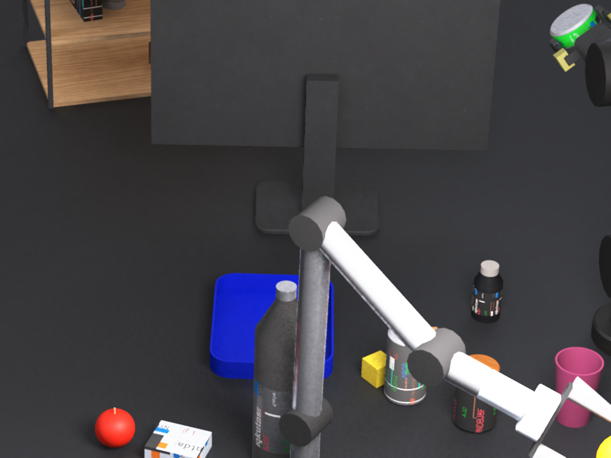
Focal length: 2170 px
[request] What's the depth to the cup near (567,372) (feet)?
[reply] 11 feet.
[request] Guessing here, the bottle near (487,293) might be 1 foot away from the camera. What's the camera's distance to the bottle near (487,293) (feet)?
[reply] 12 feet.
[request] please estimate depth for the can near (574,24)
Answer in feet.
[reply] 12 feet.
